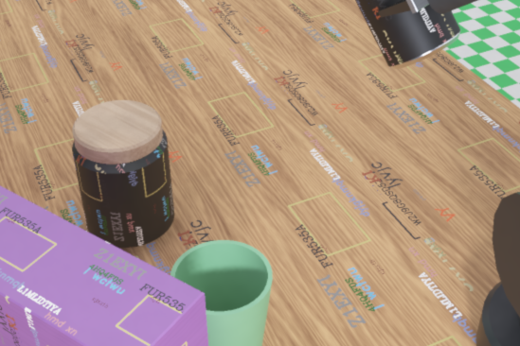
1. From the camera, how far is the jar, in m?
0.61 m.
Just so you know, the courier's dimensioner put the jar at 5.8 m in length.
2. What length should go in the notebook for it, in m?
That 5.8 m doesn't fit this picture. I'd estimate 0.12 m.
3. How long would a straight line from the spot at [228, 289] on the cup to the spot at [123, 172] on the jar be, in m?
0.13 m.
